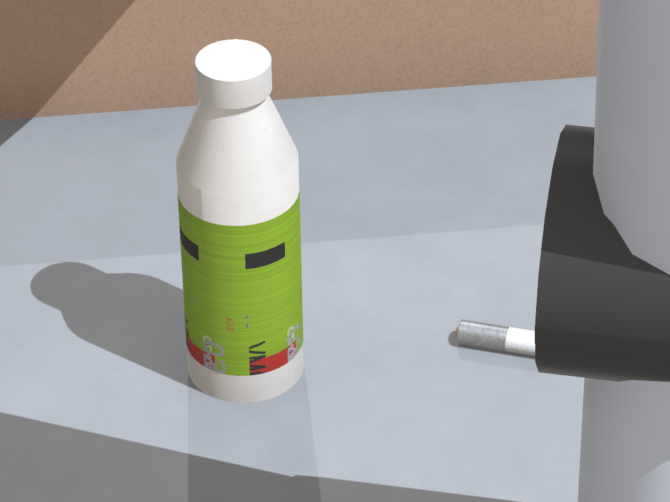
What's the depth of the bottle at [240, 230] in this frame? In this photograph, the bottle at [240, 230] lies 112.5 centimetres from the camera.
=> 112.5 centimetres
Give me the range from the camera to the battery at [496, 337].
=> About 119.9 centimetres
